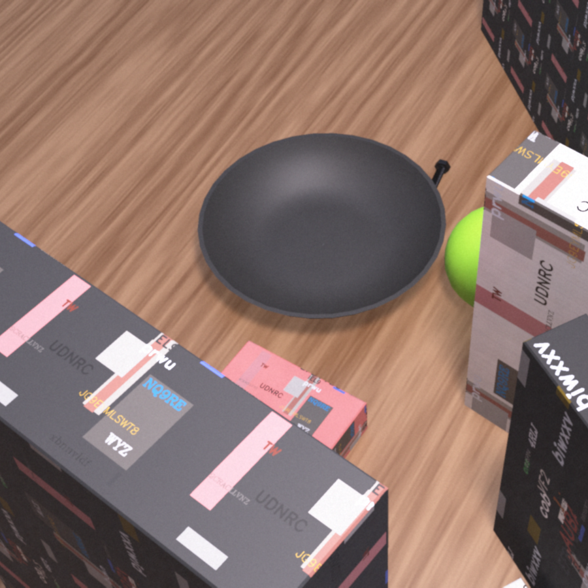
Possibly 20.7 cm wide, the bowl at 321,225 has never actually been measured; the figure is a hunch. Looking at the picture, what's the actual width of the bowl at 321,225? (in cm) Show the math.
Distance from the camera: about 73.4 cm
Opposite edges: (198, 226), (445, 226)
Size in pixels = 445 - 198 = 247 px
Focal length: about 1160 px
Physical size = distance from the camera * size in pixels / focal length = 73.4 * 247 / 1160 = 15.6 cm
